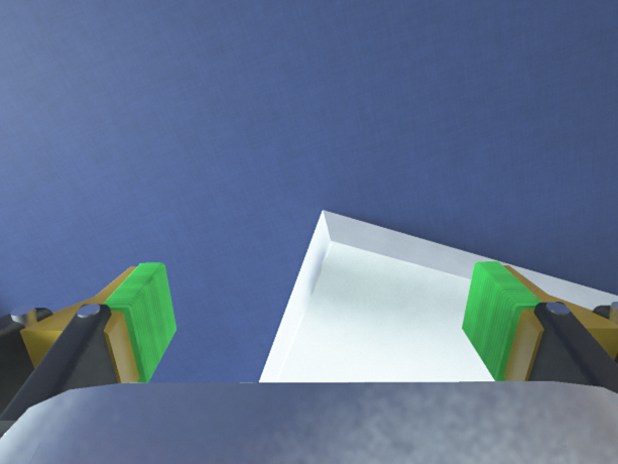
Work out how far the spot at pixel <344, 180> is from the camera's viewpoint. 165 millimetres.
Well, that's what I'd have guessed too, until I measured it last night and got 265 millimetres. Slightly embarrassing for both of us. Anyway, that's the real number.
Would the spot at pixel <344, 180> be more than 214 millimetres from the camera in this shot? Yep.
